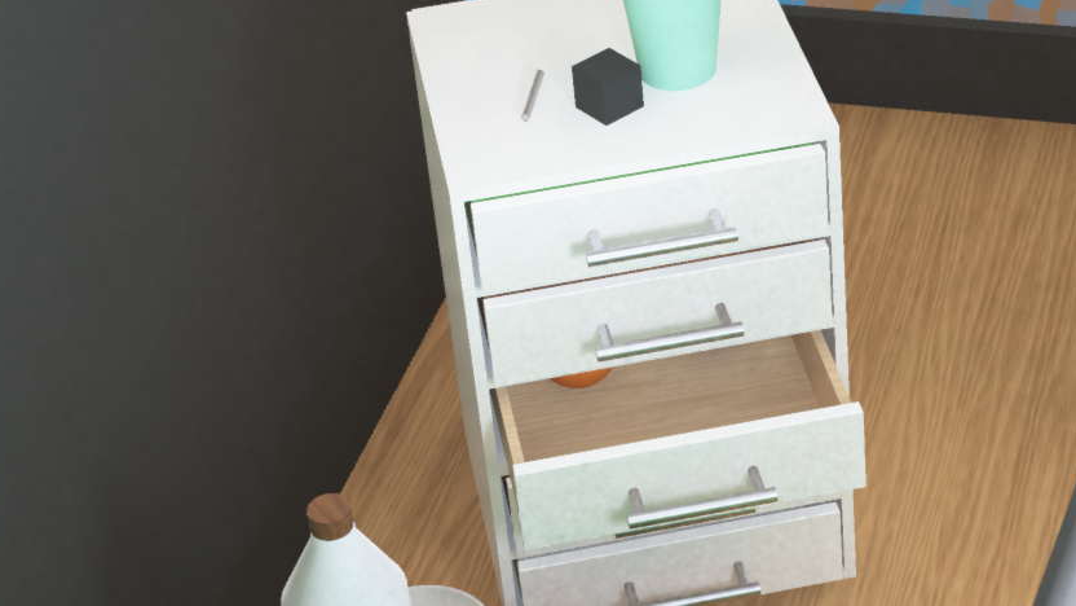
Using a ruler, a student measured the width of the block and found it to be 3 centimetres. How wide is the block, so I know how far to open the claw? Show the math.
True size = 3.0 cm, as given
There's nothing to calculate: the width is 3.0 cm.
